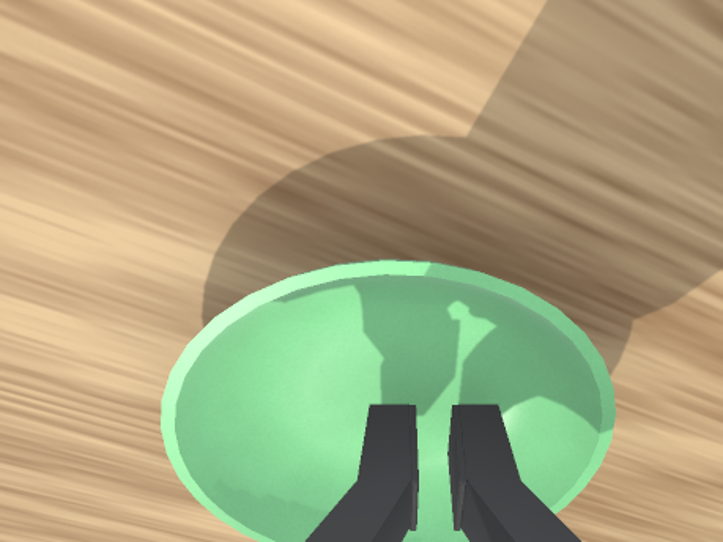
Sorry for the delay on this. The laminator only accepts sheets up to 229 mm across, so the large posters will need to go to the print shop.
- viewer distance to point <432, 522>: 171 mm.
